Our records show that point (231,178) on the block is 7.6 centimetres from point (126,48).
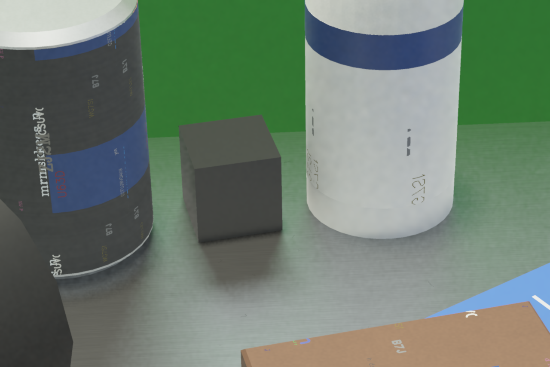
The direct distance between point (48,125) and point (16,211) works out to 4.3 centimetres.
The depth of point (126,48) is 58.4 centimetres.
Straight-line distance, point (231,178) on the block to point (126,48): 7.6 centimetres.
